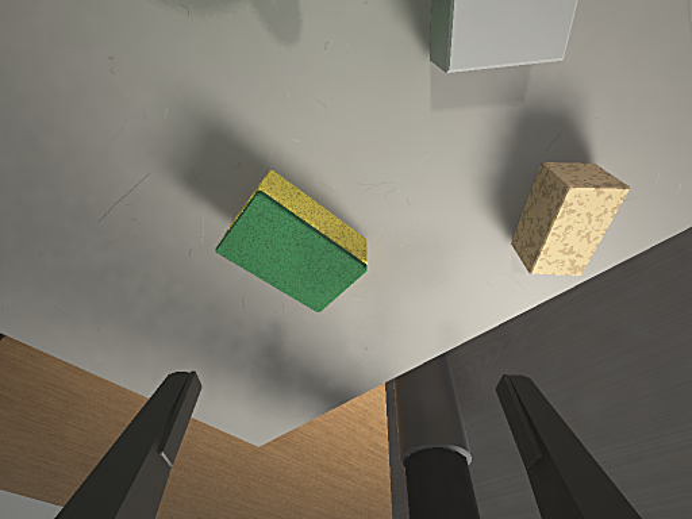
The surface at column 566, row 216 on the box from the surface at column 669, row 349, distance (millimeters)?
415 millimetres
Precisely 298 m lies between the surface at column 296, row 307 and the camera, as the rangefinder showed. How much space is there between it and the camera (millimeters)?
298 m can't be right. It looks like about 298 millimetres.
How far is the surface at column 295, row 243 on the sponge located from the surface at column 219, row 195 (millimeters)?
71 millimetres
